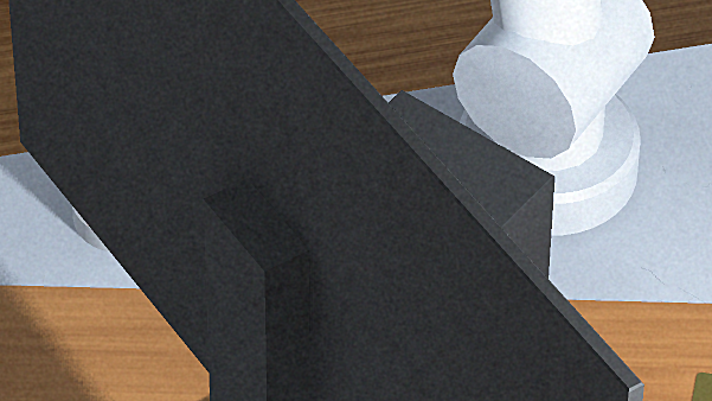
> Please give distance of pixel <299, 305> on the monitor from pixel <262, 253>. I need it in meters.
0.04 meters
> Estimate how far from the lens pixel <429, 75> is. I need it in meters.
3.46 meters
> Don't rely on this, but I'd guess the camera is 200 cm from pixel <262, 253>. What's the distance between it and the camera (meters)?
1.89 meters
